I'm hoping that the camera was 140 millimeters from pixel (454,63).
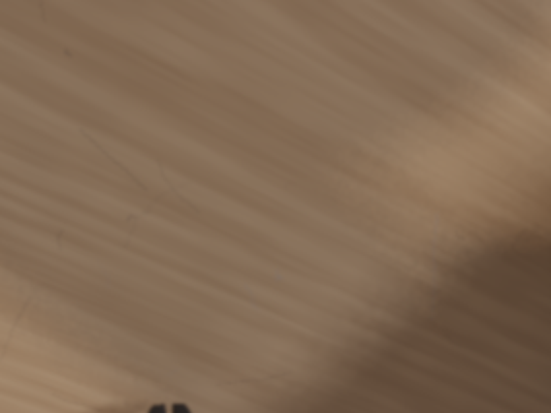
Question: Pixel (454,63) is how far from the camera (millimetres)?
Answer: 102 millimeters.

